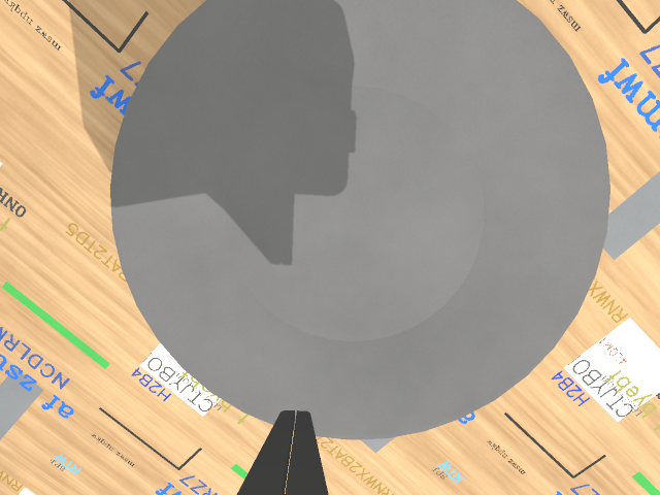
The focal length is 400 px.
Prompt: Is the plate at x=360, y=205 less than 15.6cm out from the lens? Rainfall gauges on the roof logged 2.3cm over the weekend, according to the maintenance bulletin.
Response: No.

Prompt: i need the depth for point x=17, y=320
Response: 21.7cm.

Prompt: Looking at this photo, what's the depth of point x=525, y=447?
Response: 22.2cm.

